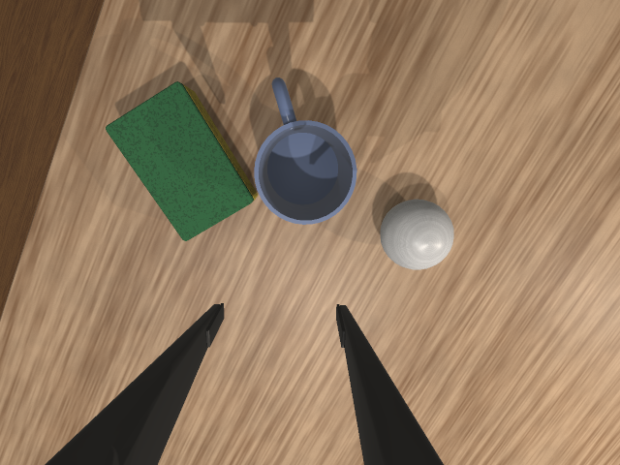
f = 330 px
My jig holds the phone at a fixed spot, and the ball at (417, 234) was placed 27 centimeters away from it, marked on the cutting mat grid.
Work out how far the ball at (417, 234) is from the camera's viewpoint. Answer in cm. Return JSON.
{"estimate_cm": 27}

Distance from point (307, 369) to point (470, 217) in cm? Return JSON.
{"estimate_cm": 23.7}

